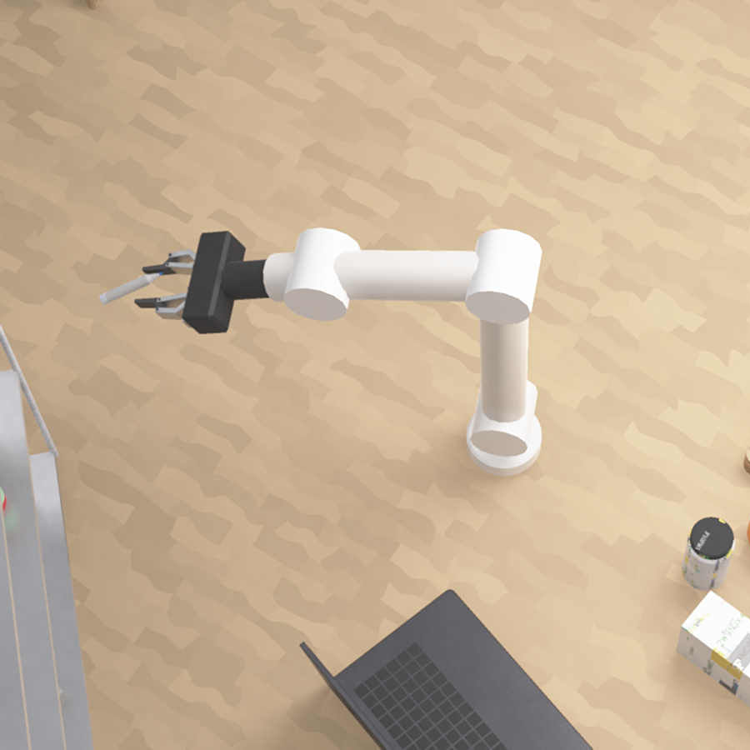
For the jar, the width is 0.06 metres.
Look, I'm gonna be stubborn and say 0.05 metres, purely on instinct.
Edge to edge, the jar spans 0.06 metres.
